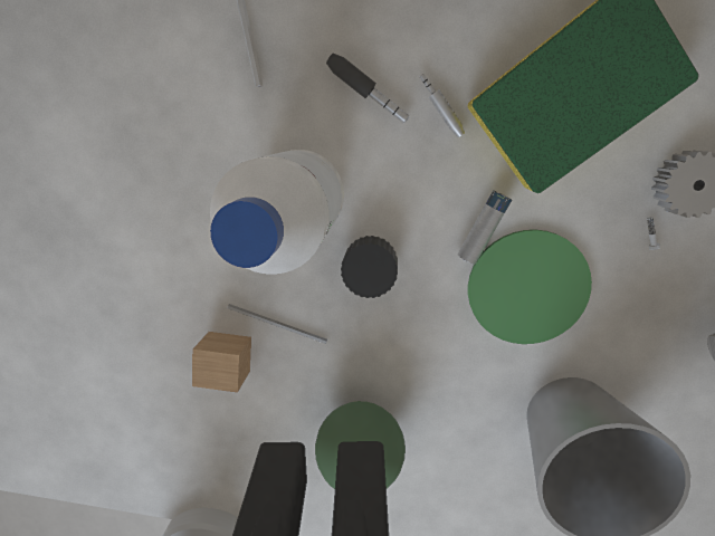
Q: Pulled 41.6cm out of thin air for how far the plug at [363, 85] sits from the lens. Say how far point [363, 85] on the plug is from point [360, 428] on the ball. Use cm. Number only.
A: 22.8
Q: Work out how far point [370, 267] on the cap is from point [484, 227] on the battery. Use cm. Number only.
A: 8.1
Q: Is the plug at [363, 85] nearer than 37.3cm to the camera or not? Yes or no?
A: yes
